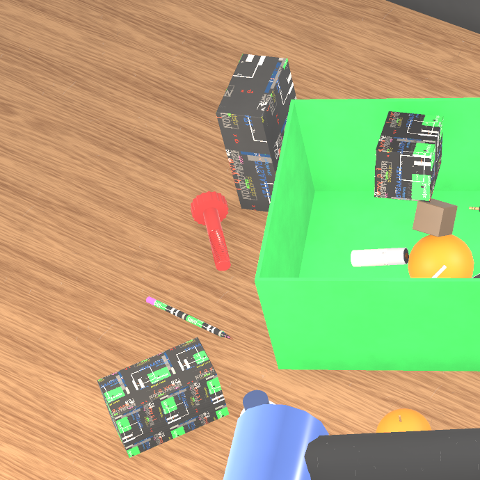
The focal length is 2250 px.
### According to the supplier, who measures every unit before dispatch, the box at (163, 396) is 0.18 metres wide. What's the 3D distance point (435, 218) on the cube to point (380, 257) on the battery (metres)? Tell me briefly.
I get 0.12 metres.

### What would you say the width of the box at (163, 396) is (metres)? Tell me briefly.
0.18 metres

